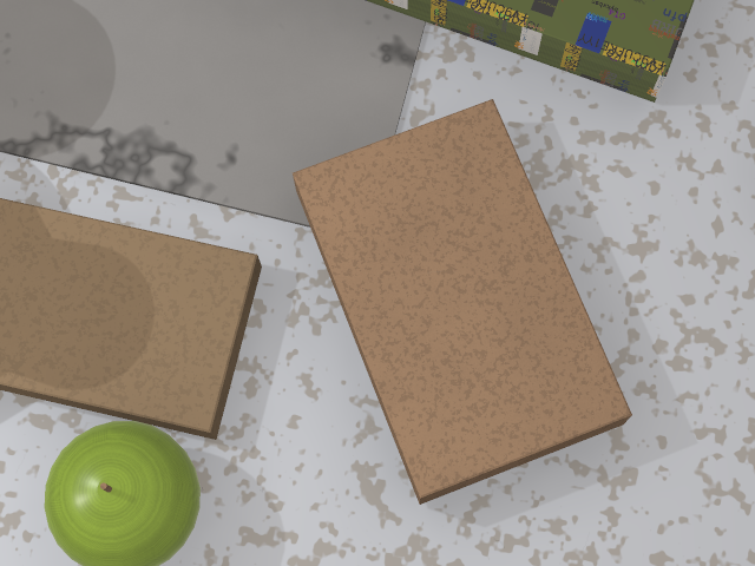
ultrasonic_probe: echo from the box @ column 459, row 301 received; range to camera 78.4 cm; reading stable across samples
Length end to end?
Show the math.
Depth ≈ 78.4 cm (as stated)
Edge pixels: (397, 134), (527, 463)
Size in the image = √((527 - 397)² + (463 - 134)²) = 354 px
Focal length ≈ 1410 px
Real size = depth · size in the image / focal length = 78.4 · 354 / 1410 = 19.7 cm
